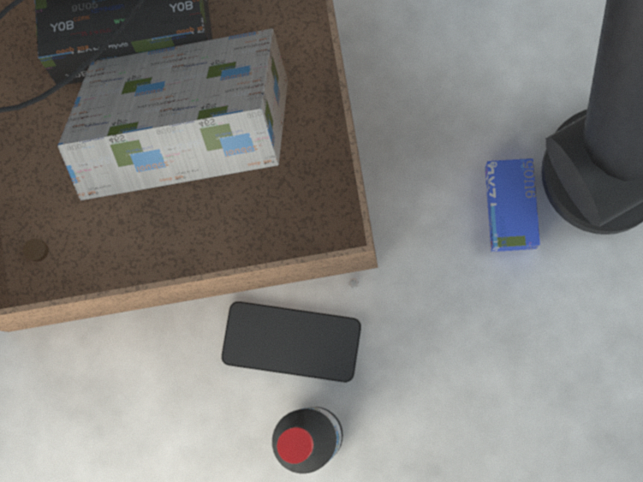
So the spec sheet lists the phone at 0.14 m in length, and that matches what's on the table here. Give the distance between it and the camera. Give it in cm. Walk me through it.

Actual size = 14.0 cm (as stated)
Edge pixels: (225, 332), (357, 351)
Apparent size = √((357 - 225)² + (351 - 332)²) = 133 px
Focal length ≈ 1220 px
Depth = focal length · actual size / apparent size = 1220 · 14.0 / 133 = 128.4 cm
